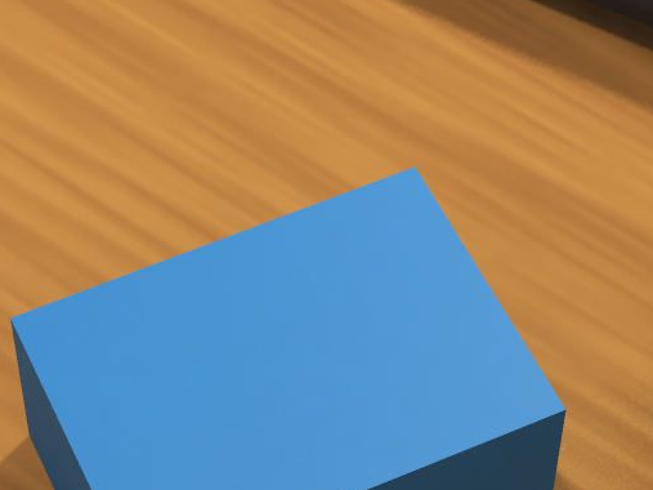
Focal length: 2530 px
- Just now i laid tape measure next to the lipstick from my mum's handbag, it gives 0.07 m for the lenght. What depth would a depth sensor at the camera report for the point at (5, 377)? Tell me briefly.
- It's about 0.43 m away.
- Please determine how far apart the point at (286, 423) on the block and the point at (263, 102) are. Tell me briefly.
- Roughly 0.1 m in a straight line.
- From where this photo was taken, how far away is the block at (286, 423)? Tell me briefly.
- That's 0.39 m.
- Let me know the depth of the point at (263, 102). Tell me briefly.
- 0.47 m from the camera.
